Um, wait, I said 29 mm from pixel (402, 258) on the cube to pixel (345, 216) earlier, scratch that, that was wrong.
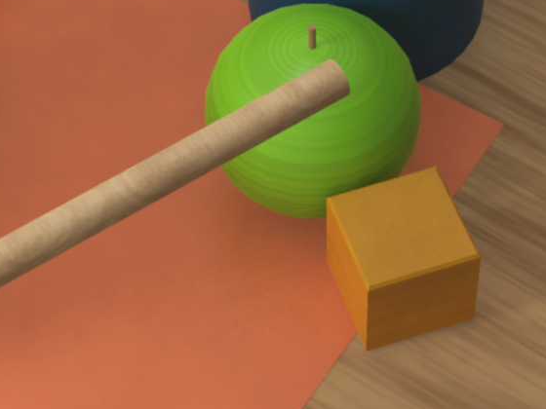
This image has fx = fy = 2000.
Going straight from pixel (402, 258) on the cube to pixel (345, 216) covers 25 mm.
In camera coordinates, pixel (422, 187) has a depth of 664 mm.
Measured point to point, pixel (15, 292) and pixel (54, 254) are 232 mm apart.
